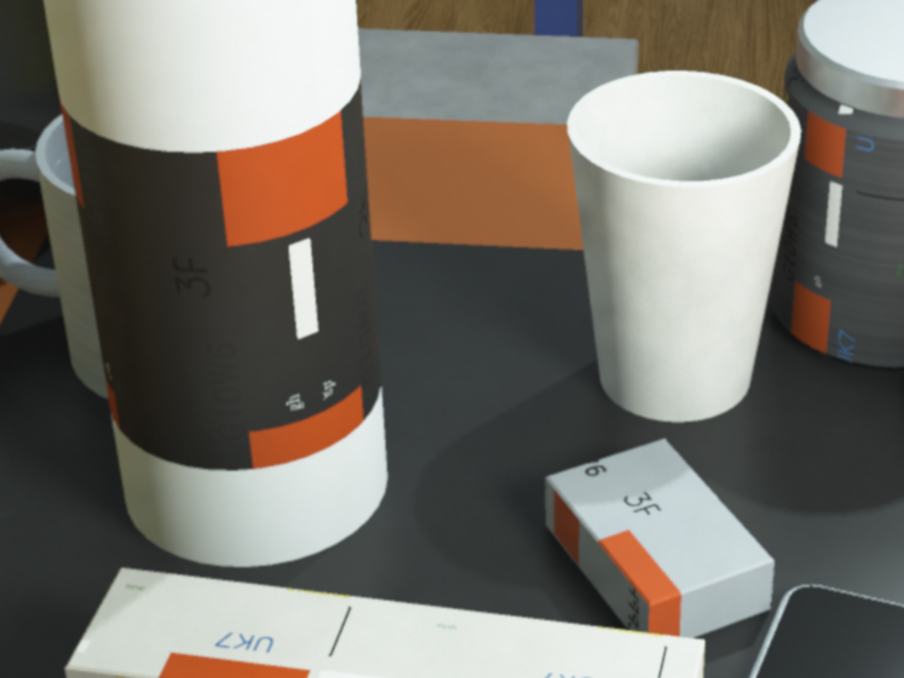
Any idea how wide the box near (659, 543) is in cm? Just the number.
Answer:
5
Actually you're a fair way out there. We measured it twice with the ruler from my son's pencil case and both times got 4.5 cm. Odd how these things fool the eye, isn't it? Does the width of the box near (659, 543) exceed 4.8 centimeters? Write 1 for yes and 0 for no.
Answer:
0
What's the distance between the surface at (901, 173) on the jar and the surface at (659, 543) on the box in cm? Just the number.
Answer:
14.6
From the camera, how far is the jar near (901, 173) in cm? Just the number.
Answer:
66.3
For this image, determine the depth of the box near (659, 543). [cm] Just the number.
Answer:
60.8
